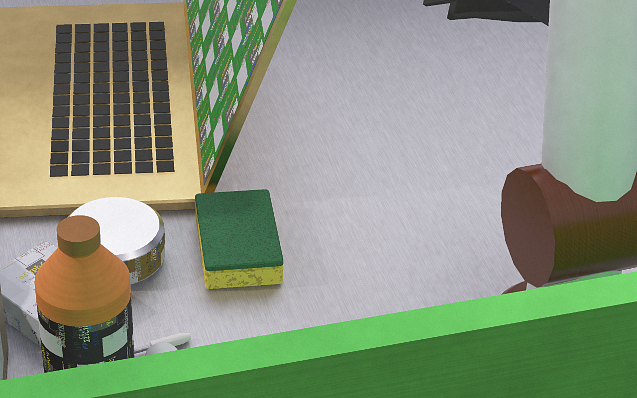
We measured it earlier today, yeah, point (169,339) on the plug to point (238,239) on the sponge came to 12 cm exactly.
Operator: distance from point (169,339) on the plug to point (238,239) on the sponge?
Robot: 12 cm
